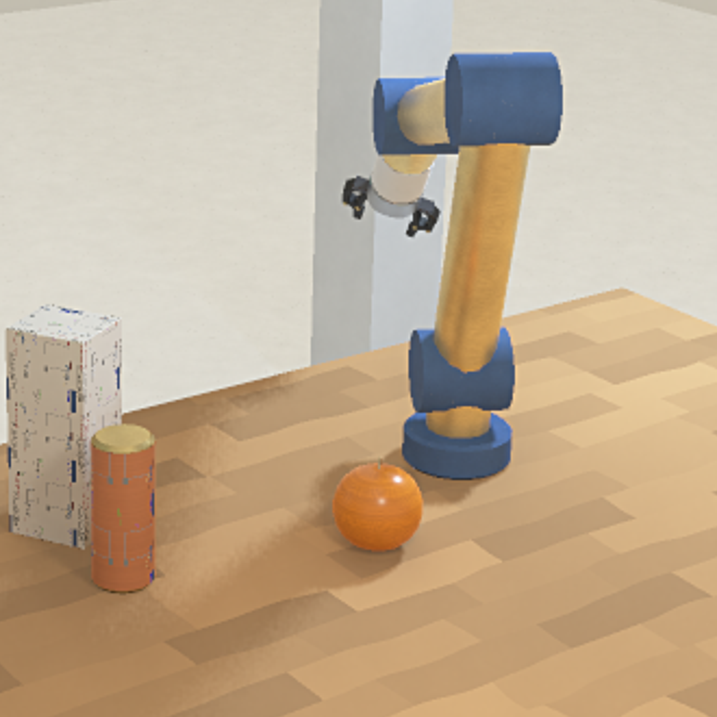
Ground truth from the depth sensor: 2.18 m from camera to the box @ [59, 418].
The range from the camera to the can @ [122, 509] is 2.09 m.
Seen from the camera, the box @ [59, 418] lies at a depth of 2.18 m.
